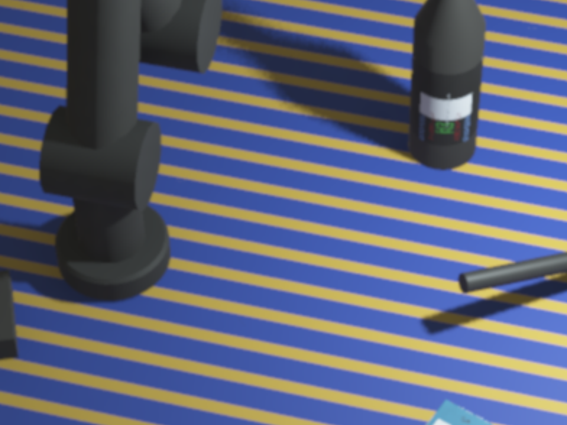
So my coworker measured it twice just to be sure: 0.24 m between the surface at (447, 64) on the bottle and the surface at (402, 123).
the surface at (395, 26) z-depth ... 3.07 m
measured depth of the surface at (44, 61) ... 3.04 m
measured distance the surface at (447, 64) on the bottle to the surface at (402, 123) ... 0.24 m
